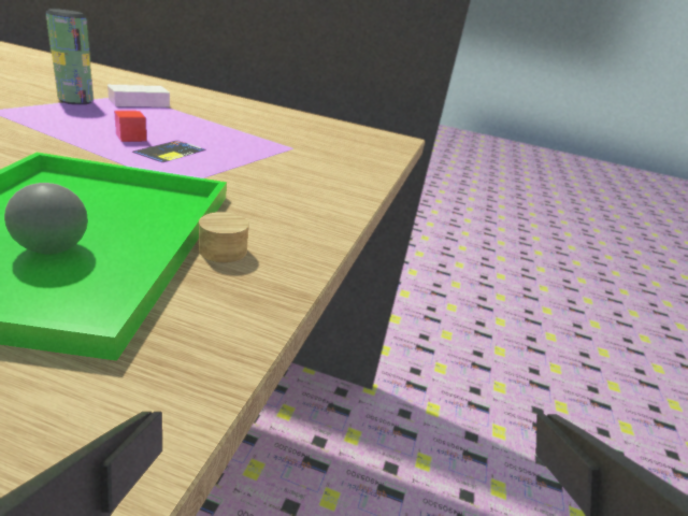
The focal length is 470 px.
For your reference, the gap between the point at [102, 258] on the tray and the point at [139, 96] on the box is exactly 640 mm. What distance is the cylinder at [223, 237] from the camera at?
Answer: 503 mm
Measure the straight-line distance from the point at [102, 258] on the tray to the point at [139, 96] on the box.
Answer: 640 mm
